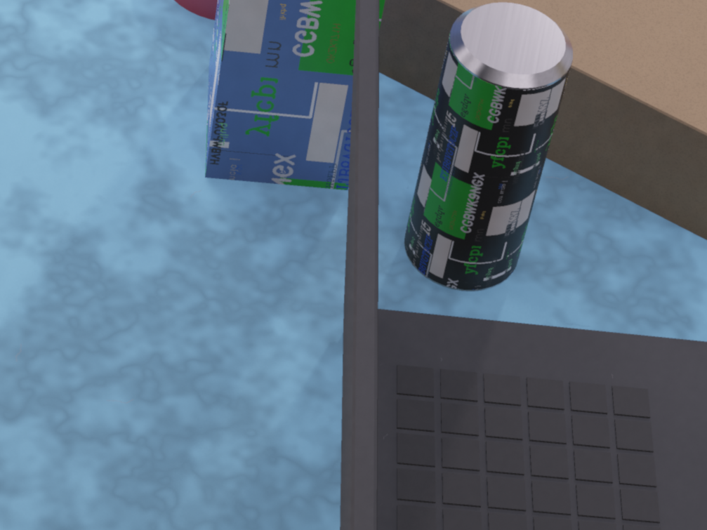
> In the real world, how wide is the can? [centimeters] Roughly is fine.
Looks like 5 centimetres.
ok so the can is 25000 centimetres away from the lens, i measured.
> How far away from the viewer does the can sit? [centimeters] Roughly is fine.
I think there's been a mix-up: it looks like 108 centimetres, not 25000 centimetres.
